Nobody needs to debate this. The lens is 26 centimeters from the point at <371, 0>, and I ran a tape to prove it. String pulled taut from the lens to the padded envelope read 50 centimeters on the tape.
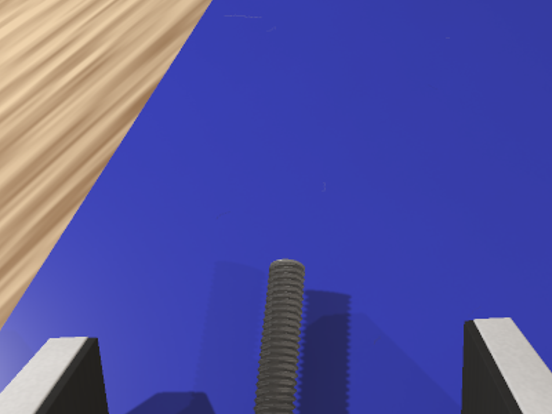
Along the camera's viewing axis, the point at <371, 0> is 26 centimeters out.
